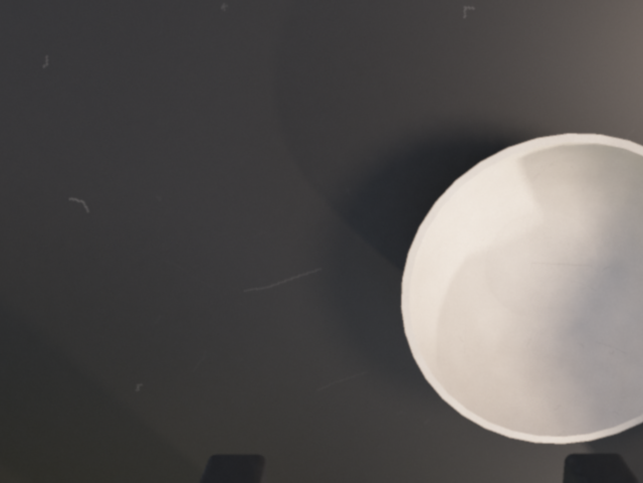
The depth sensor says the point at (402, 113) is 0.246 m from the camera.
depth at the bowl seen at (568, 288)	0.254 m
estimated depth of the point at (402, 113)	0.246 m
